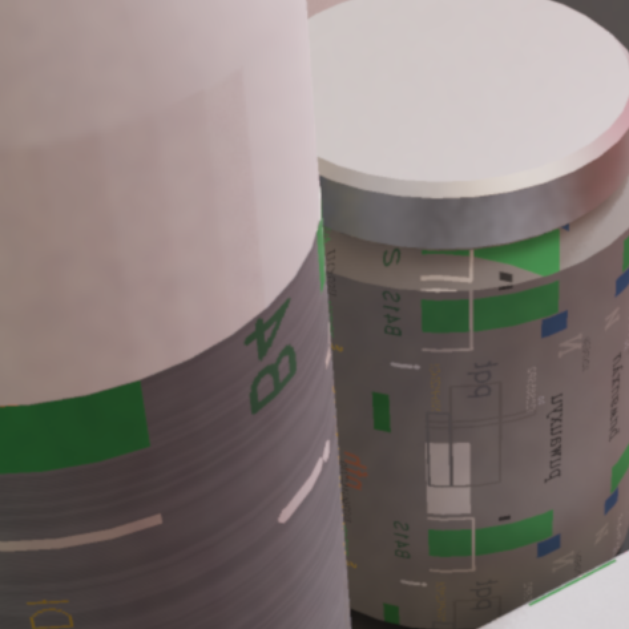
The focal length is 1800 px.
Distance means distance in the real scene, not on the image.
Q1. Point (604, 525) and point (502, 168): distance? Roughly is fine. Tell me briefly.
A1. About 0.1 metres, straight-line.

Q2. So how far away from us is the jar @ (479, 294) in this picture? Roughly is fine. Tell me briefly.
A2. About 0.32 metres from the camera.

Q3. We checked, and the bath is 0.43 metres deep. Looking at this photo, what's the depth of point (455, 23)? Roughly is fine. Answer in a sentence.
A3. I'd say 0.35 metres.

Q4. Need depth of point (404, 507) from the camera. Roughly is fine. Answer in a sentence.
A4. That's 0.35 metres.

